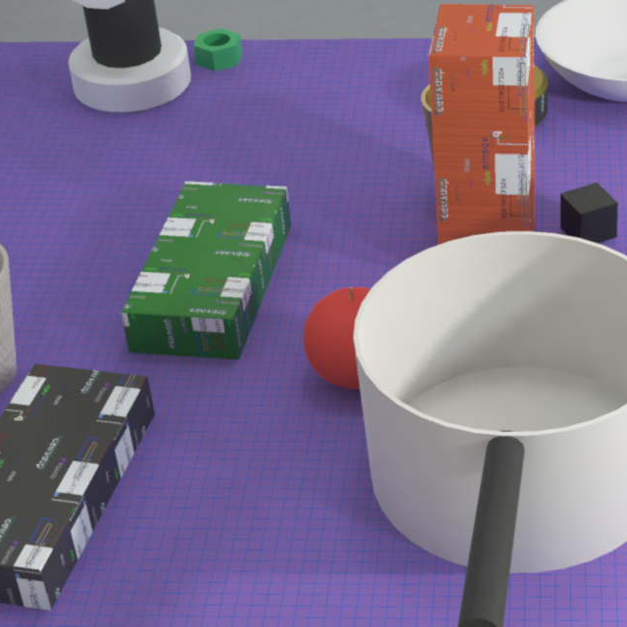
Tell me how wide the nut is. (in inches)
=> Roughly 1.6 in.
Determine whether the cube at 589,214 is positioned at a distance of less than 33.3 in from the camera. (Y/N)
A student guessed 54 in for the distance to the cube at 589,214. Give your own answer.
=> N
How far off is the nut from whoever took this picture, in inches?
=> It's 59 in away.
